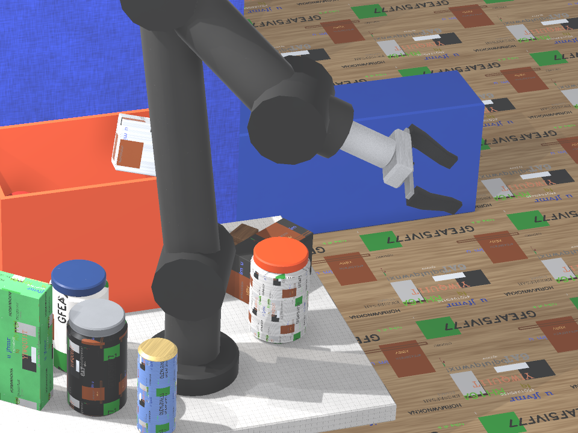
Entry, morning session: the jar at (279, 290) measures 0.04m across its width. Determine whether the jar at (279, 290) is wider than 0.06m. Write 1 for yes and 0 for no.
0
